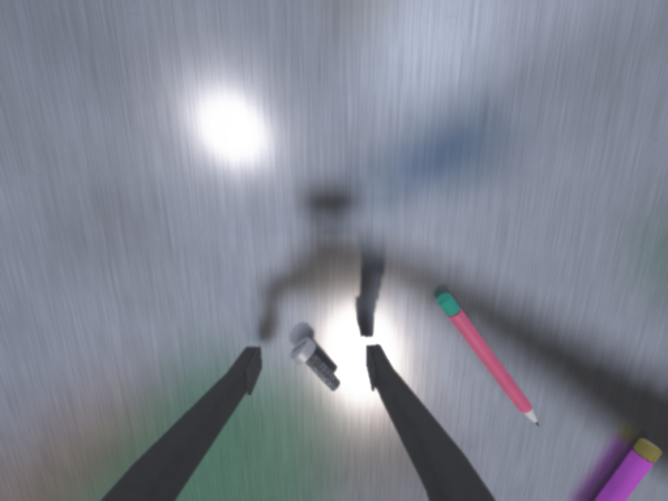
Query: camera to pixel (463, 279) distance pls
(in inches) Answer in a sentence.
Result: Pixel (463, 279) sits 5.7 in from the camera.
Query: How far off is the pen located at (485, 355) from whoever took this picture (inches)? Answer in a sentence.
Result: Relative to the camera, the pen located at (485, 355) sits at a depth of 5.7 in.
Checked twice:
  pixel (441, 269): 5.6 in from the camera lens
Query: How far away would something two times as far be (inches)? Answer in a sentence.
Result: Going by the figure you gave, it's 11.2 in.
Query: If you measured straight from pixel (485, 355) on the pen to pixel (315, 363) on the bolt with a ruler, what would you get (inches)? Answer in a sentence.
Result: Going straight from pixel (485, 355) on the pen to pixel (315, 363) on the bolt covers 4 in.
